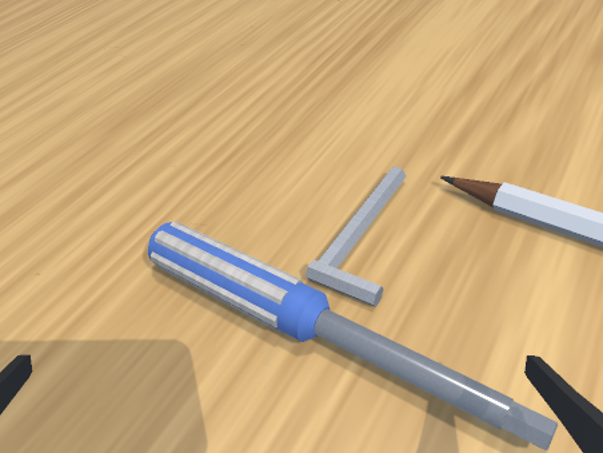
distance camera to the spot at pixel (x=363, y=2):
34 centimetres
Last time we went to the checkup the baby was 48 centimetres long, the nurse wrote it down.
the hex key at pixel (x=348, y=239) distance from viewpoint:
18 centimetres
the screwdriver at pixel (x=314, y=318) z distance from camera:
15 centimetres
